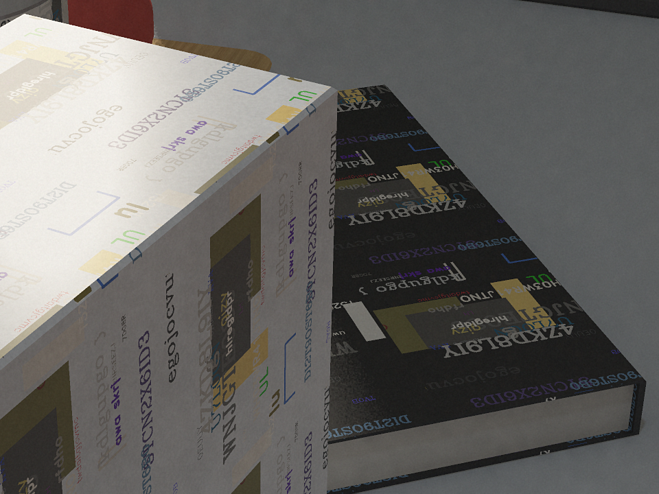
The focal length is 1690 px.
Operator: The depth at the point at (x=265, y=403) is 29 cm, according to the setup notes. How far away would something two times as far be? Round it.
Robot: 58 cm
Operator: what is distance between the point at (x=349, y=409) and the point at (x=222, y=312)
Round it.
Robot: ~18 cm
